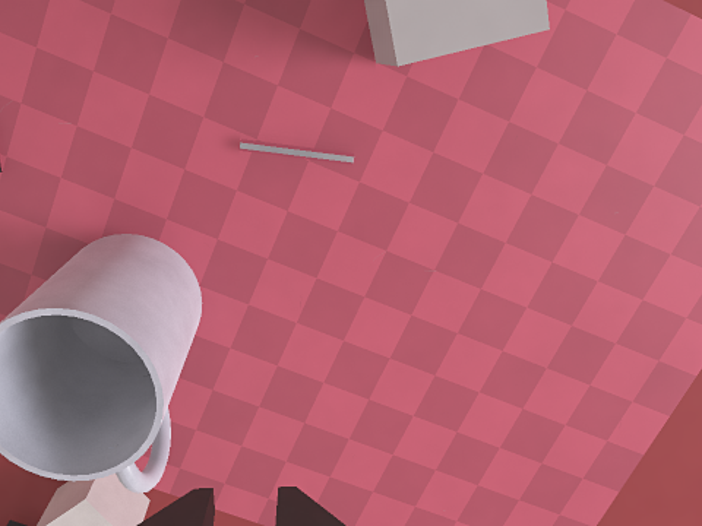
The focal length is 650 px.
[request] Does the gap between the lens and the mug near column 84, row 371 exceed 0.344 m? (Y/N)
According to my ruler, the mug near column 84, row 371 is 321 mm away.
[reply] N
